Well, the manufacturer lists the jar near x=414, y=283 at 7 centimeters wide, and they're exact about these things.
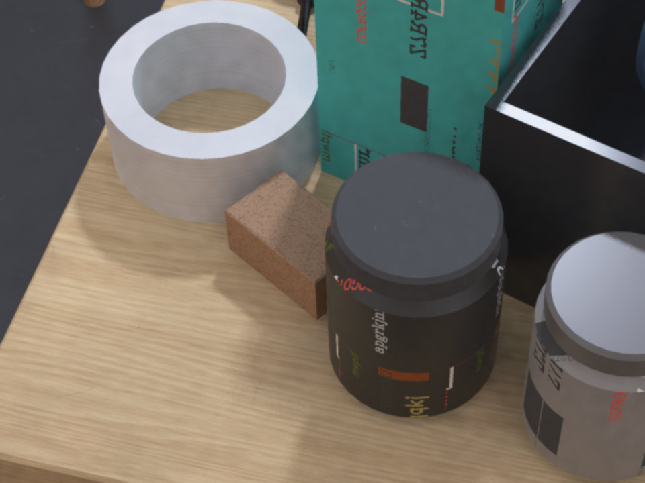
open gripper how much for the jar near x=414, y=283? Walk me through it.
Physical size ≈ 7.0 cm (from the question)
There's nothing to calculate: the width is 7.0 cm.
